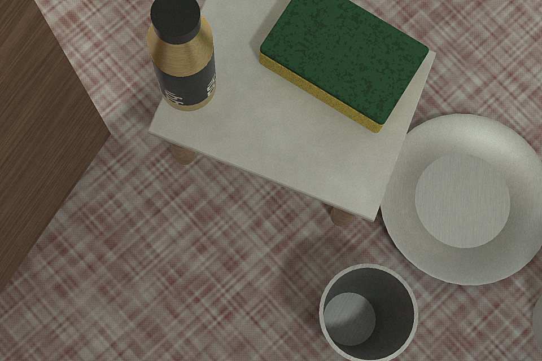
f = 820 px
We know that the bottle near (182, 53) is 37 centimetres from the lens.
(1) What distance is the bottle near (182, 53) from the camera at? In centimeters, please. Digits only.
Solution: 37
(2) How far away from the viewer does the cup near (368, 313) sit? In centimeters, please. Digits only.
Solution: 49.5
